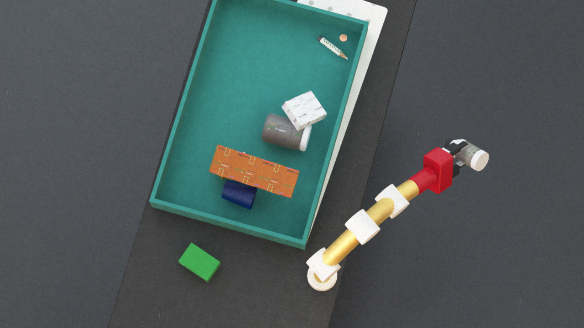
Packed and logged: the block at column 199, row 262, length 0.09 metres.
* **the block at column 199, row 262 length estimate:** 0.09 metres.
